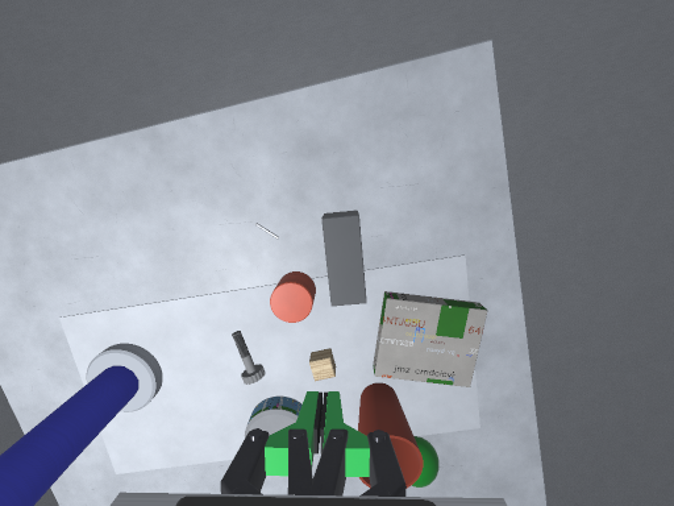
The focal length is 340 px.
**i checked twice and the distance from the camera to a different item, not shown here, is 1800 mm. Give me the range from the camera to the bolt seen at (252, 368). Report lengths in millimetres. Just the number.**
427

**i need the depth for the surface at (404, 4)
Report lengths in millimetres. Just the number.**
1002

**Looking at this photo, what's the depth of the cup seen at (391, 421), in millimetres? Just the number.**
367

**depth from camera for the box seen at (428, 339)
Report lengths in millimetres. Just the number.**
405

